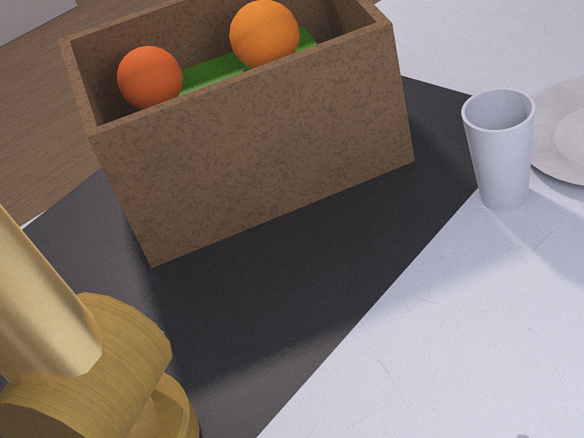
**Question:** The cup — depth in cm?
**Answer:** About 78.3 cm.

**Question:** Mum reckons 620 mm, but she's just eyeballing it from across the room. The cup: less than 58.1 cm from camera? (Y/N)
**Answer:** N.

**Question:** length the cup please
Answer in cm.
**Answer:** About 11.9 cm.

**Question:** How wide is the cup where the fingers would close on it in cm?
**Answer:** About 5.9 cm.

